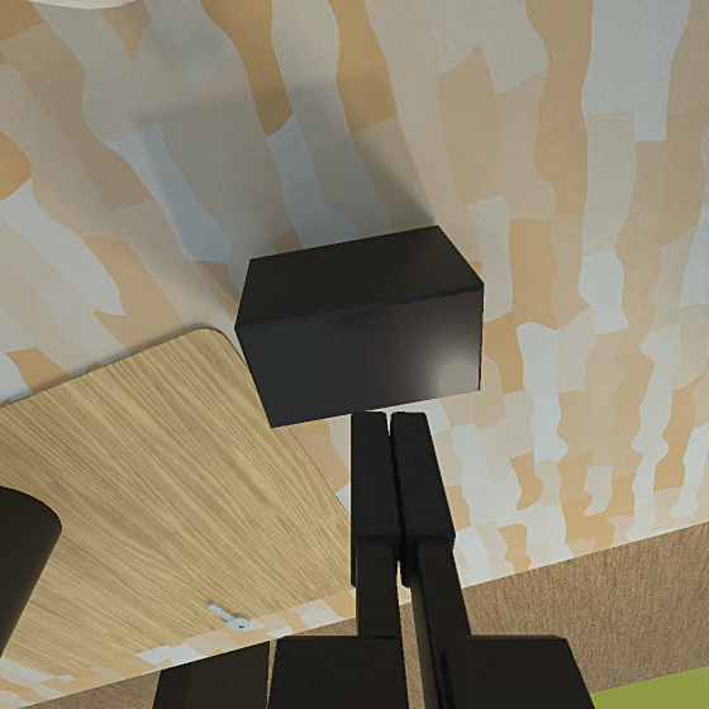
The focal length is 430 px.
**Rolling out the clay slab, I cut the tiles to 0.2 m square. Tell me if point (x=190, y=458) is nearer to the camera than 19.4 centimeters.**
no

